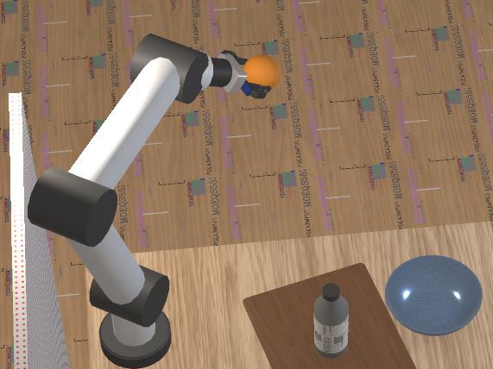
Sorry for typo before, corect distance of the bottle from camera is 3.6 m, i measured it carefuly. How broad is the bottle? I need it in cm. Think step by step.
Depth = 360.0 cm (given)
Endpoints: (314, 320), (347, 320)
Apparent span = 347 - 314 = 33 px
Focal length ≈ 2050 px
Real span = depth * apparent span / focal length = 360.0 * 33 / 2050 = 5.8 cm
